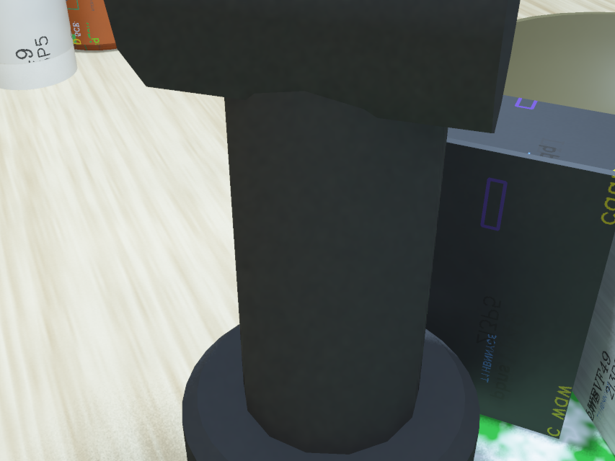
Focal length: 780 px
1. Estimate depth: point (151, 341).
Approx. 25.8 cm.
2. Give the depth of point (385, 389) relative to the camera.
Approx. 16.6 cm.
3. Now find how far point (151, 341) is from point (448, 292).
Approx. 10.4 cm.
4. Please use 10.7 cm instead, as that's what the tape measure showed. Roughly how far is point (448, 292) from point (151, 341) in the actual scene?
10.7 cm.
